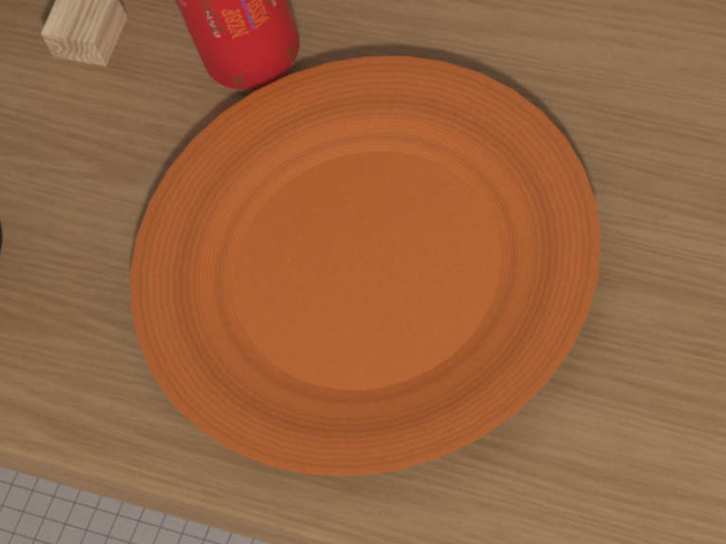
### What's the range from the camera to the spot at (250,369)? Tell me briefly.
1.124 meters or so.

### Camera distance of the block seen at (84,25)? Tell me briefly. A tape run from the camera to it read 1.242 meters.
1.242 meters.

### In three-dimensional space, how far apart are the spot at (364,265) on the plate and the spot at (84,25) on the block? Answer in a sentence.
I get 0.217 meters.

